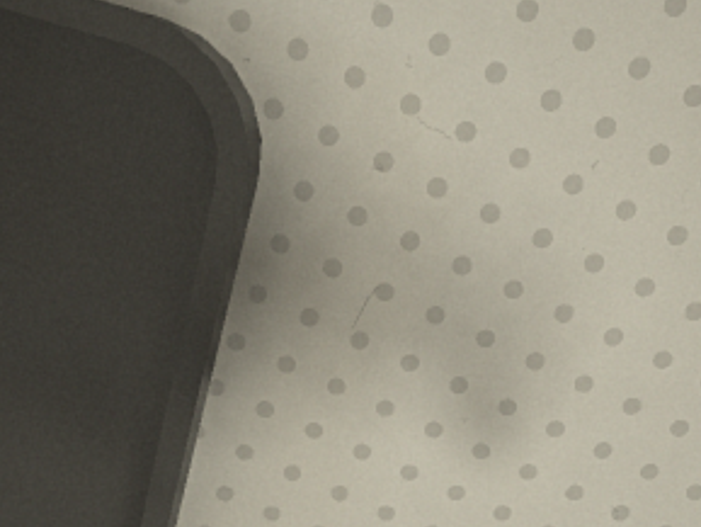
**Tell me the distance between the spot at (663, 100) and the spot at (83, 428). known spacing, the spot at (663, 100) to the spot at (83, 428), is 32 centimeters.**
32 centimeters

